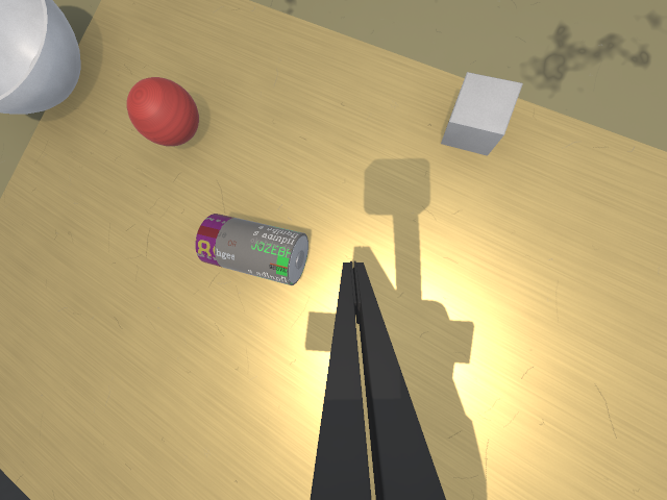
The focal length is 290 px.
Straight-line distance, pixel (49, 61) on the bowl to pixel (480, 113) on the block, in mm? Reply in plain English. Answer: Straight-line distance, pixel (49, 61) on the bowl to pixel (480, 113) on the block: 288 mm.
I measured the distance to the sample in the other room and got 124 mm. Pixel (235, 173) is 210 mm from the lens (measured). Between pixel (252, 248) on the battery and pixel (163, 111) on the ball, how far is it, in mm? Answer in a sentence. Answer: Taking depth into account, pixel (163, 111) on the ball and pixel (252, 248) on the battery are 106 mm apart.
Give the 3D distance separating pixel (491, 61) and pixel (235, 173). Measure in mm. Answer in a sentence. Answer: In the real scene, pixel (491, 61) and pixel (235, 173) are separated by 183 mm, point to point.
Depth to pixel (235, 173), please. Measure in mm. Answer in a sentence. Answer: Pixel (235, 173) is at a depth of 210 mm.
